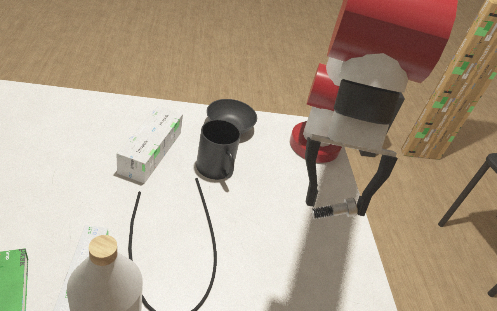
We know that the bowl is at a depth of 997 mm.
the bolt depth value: 472 mm.
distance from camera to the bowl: 997 mm.
